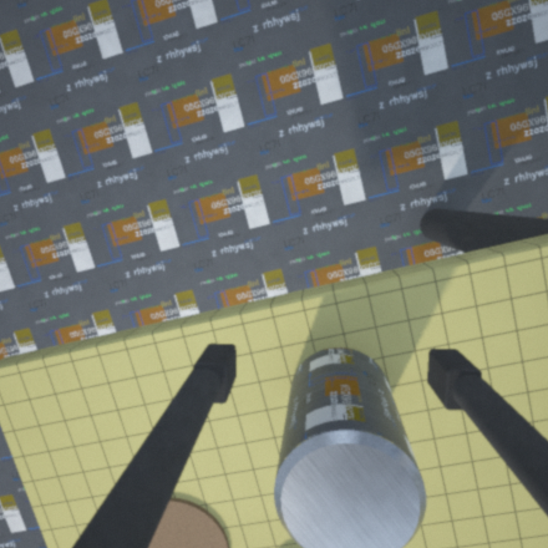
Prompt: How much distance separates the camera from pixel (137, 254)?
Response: 1176 mm

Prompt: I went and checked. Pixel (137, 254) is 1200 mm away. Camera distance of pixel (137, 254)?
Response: 1200 mm

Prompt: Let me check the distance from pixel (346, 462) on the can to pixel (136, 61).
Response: 1218 mm

